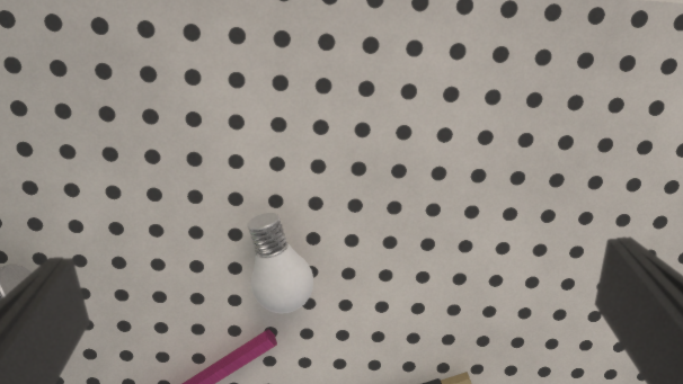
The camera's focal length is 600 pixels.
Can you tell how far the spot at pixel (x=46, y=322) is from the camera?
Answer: Approximately 3.7 inches.
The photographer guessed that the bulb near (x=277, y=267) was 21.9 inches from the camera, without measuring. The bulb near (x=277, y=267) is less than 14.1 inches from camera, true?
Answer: Yep.
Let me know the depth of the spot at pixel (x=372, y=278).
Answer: Approximately 9.2 inches.
